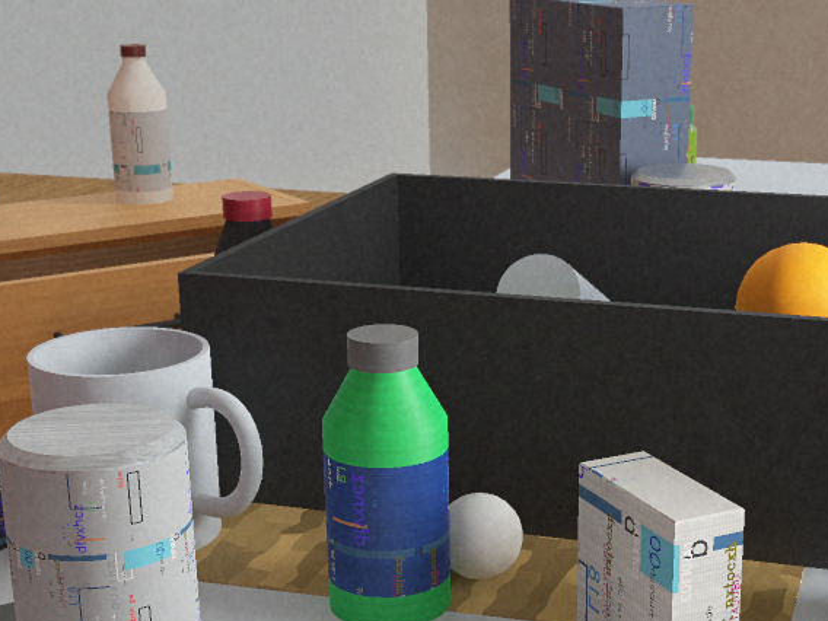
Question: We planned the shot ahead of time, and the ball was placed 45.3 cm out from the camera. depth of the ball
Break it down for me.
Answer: Distance from the camera ≈ 45.3 cm (your figure)
Answer: 45.3 cm
